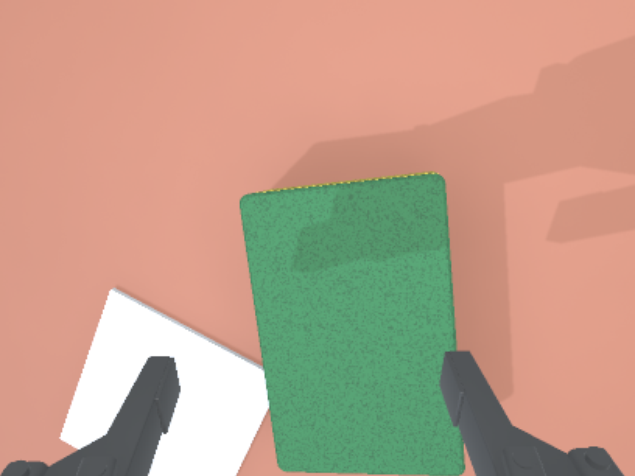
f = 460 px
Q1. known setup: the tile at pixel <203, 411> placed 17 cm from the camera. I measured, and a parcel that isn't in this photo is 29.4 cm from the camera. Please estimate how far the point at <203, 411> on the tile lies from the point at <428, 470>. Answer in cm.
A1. Straight line: 8.4 cm.

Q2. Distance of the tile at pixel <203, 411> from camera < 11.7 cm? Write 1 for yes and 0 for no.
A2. 0

